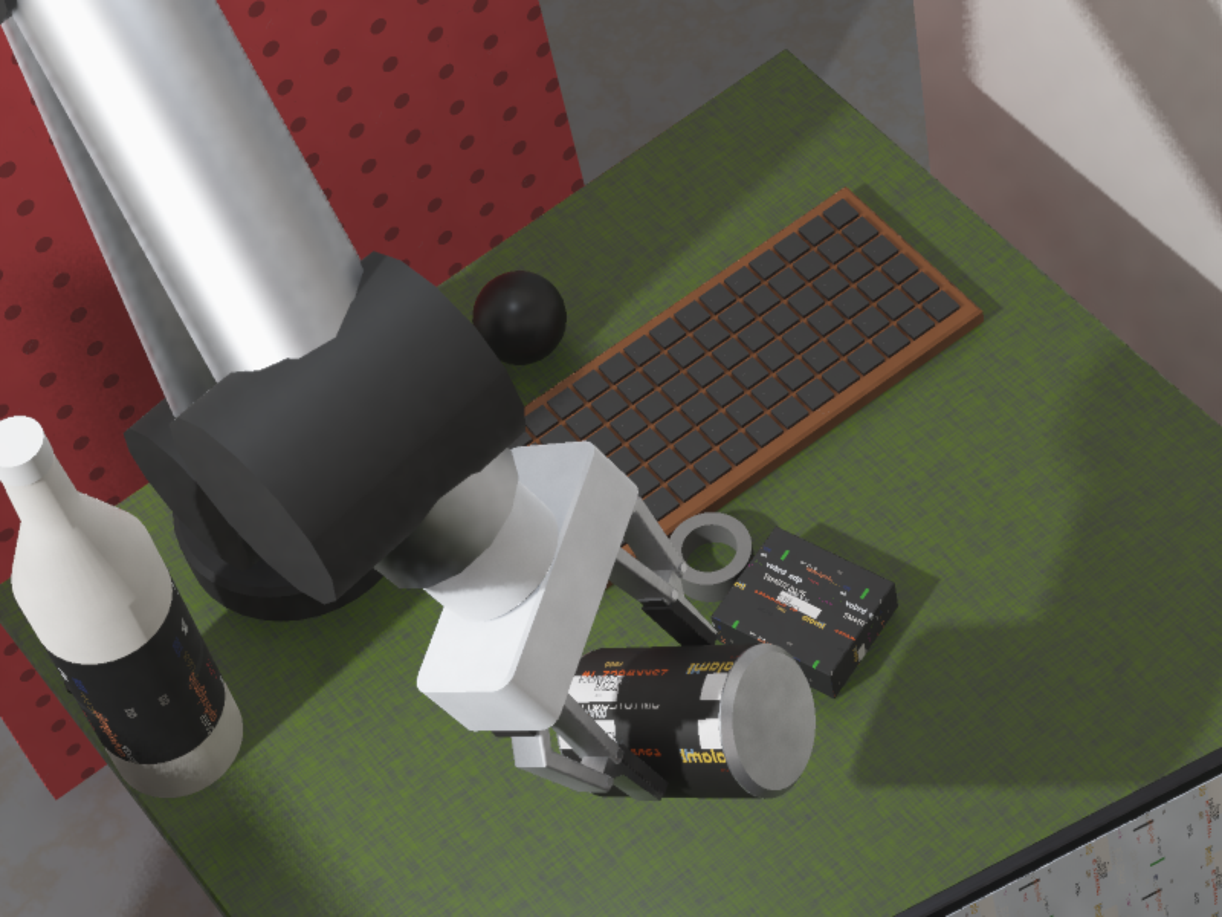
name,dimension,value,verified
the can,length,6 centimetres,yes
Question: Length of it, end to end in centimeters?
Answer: 6 centimetres

